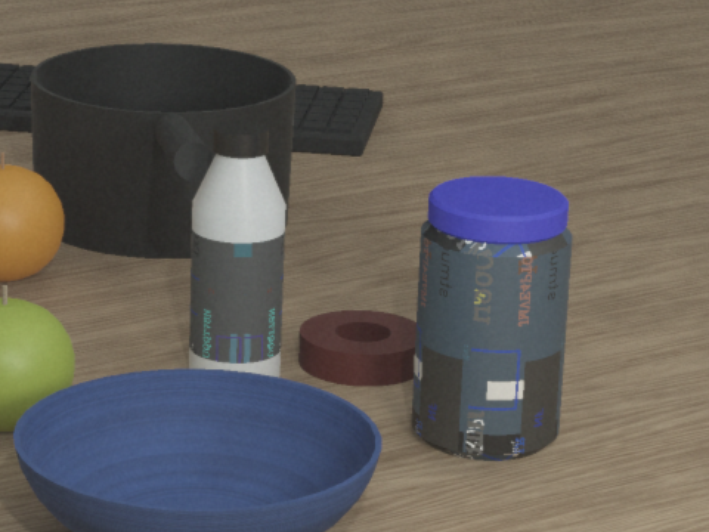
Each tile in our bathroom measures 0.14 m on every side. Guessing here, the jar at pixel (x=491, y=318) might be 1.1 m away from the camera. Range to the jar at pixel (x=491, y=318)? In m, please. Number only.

1.41

